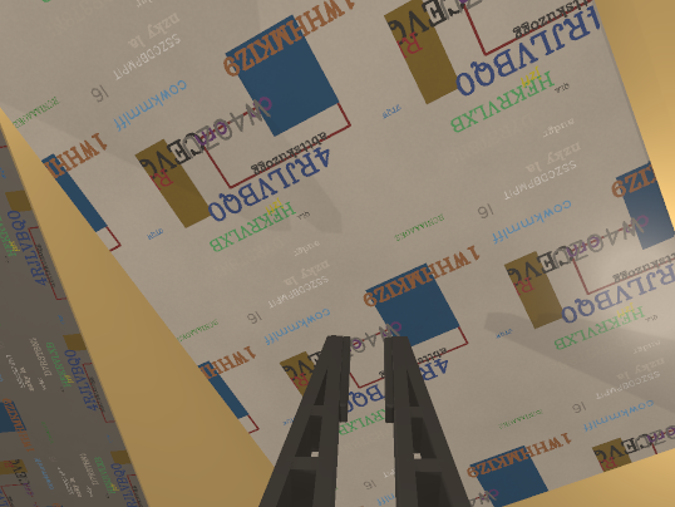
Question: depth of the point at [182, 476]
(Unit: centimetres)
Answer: 24.9 centimeters, roughly.

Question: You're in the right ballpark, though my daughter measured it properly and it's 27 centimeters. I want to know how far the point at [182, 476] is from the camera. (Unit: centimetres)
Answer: 27 centimeters from the camera.

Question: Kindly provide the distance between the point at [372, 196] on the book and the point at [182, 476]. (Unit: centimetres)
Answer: 15.7 centimeters

